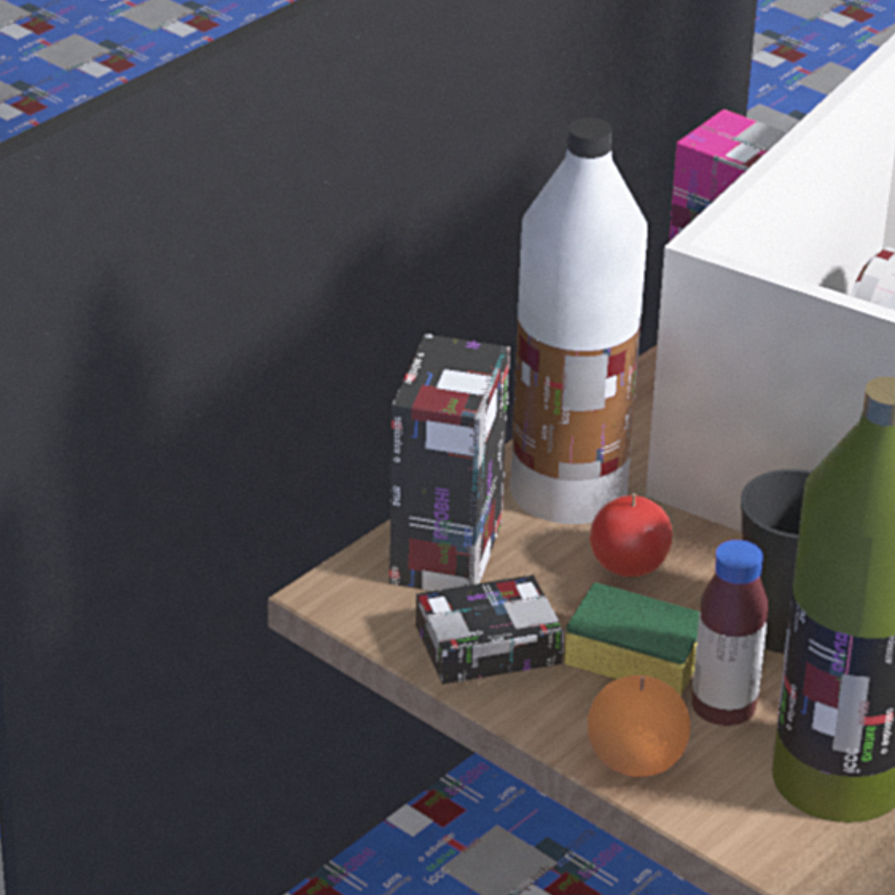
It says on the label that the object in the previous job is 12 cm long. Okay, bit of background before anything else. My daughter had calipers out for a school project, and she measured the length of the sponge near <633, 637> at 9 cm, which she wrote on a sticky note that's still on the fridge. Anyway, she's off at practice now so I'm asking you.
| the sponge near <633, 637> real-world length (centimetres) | 9 |
